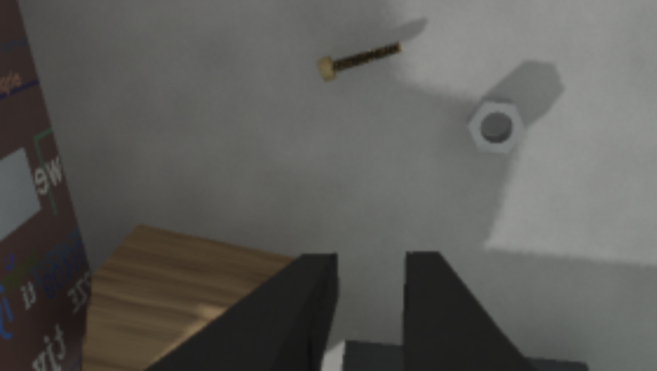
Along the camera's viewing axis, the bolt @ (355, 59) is 23.4 centimetres out.
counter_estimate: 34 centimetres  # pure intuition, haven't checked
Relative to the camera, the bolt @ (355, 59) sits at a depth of 23.4 centimetres.
